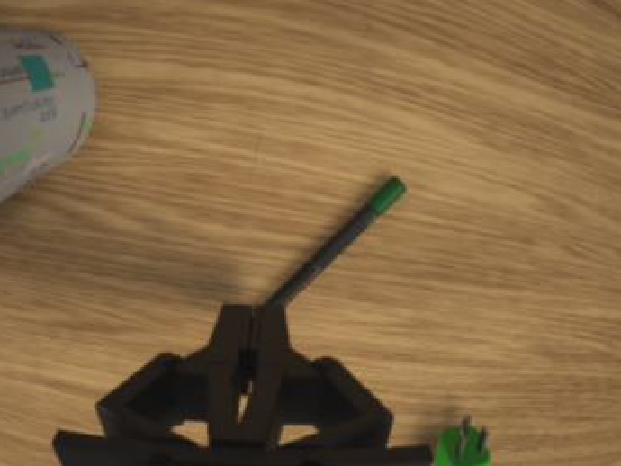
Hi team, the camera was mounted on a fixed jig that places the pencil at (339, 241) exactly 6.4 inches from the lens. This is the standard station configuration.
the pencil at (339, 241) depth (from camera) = 6.4 inches
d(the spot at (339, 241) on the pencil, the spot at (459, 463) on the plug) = 5.3 inches
